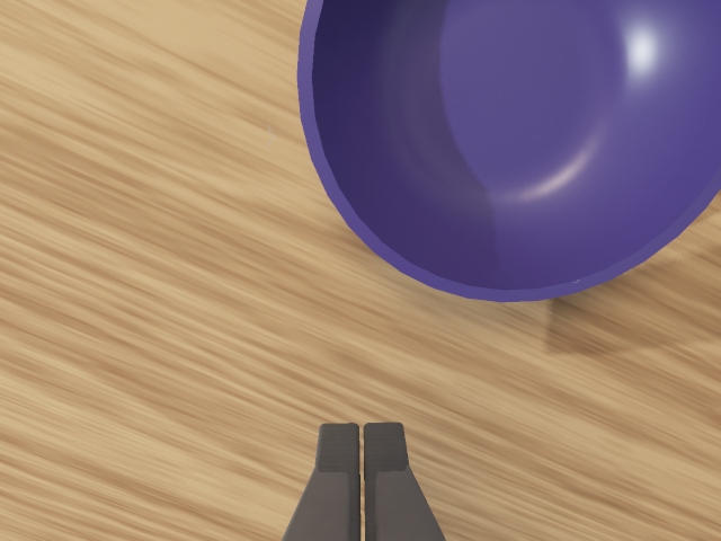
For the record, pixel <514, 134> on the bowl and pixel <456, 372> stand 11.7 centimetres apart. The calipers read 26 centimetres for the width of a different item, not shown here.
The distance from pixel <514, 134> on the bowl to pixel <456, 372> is 11.7 centimetres.
